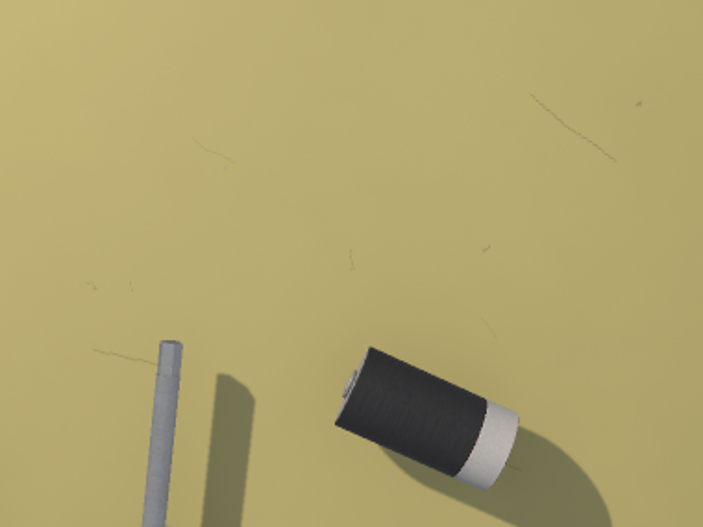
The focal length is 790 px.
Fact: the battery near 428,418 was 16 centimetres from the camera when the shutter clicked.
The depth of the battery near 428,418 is 16 centimetres.
